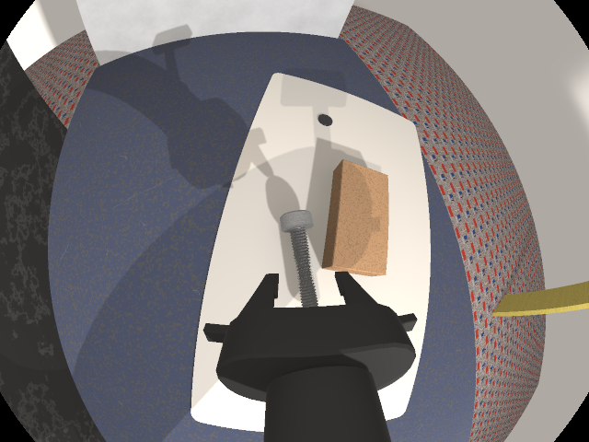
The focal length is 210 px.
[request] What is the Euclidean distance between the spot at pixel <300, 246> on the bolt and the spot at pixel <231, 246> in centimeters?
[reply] 6.6
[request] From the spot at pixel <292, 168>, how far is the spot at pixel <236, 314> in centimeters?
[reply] 16.4
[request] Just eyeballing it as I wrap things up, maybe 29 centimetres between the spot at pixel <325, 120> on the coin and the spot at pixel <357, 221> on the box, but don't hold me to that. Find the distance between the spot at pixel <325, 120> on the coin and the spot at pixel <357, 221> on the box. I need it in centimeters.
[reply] 15.3
